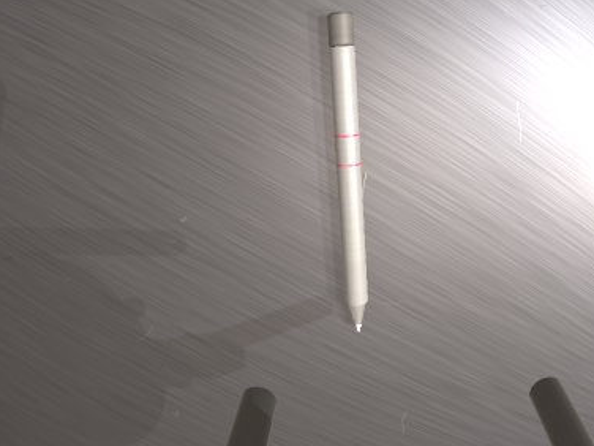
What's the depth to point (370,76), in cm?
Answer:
18.8 cm
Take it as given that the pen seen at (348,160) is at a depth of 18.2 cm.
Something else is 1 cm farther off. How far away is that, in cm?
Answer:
19.2 cm
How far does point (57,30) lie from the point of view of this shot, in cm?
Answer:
18.7 cm
